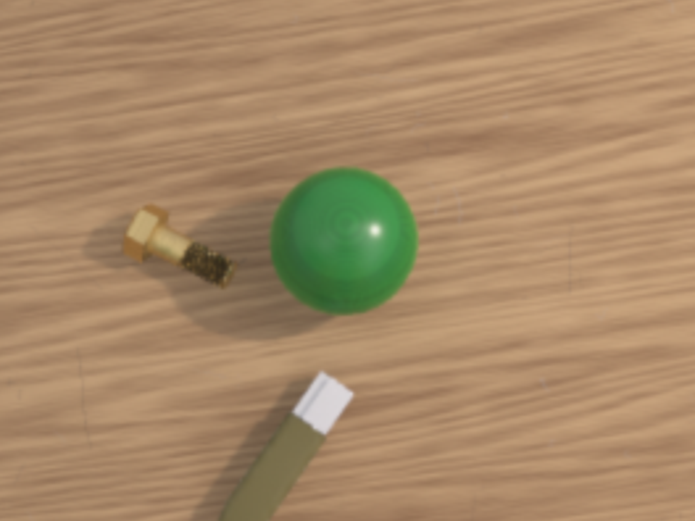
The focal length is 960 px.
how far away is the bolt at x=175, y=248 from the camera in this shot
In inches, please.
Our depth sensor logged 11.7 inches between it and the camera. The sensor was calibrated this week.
11.7 inches
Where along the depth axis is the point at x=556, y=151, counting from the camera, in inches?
12.8 inches
